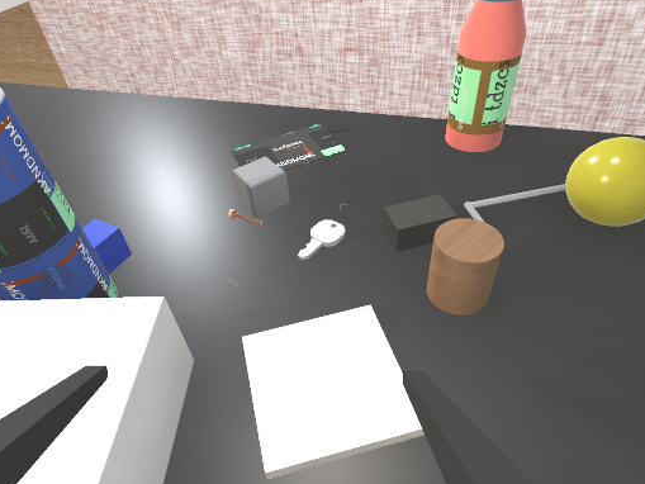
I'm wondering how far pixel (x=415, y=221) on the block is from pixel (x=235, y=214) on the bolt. 12.5 centimetres
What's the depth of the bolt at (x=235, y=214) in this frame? 31.5 centimetres
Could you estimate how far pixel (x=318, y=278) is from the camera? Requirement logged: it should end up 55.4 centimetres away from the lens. 27 centimetres
